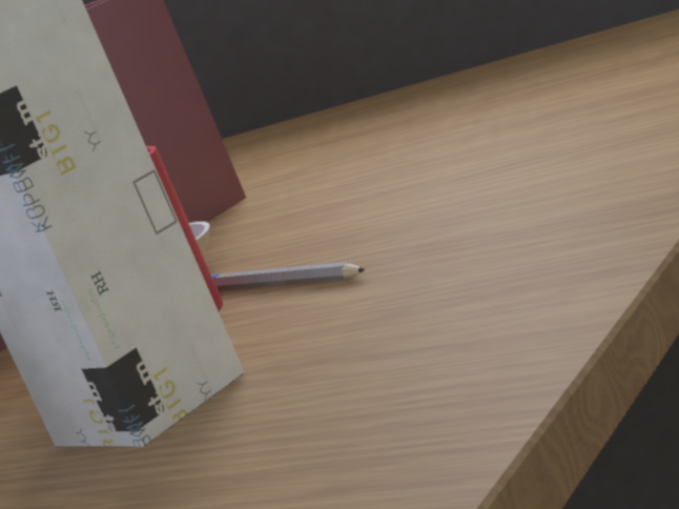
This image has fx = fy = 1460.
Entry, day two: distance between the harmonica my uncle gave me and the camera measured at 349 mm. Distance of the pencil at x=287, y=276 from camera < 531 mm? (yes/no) No.
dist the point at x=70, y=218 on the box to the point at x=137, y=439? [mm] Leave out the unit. 100
